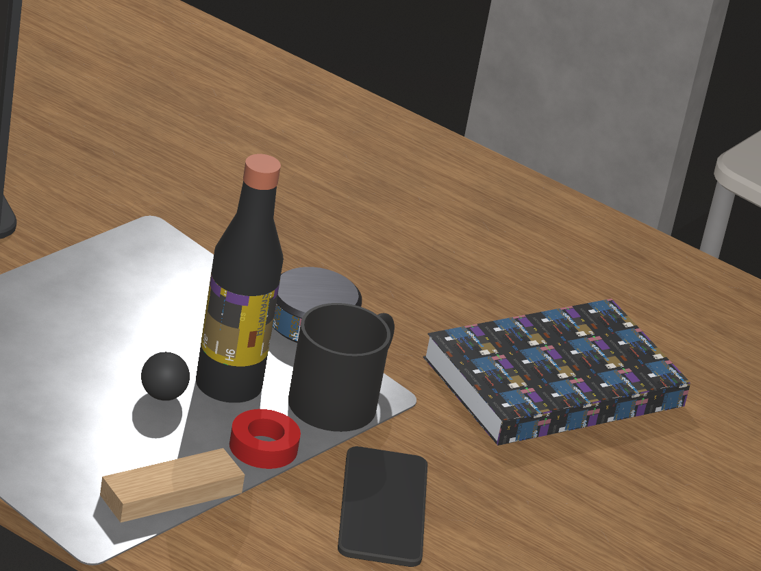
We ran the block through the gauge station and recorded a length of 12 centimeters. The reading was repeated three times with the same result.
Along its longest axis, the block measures 12 centimeters.
